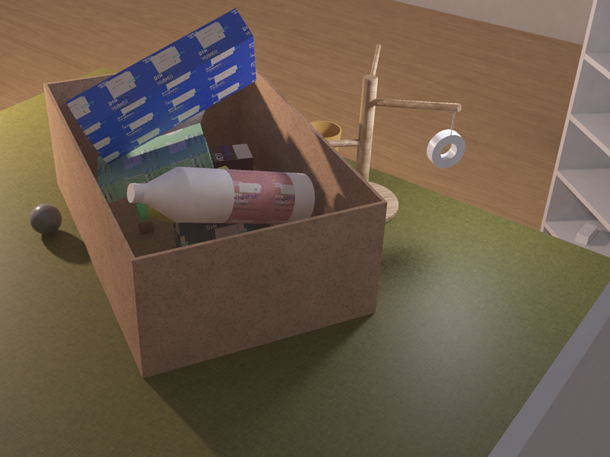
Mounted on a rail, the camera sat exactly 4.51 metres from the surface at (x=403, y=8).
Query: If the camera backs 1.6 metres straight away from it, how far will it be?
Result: 6.11 metres.
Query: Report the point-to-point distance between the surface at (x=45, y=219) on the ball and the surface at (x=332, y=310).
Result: 0.56 metres.
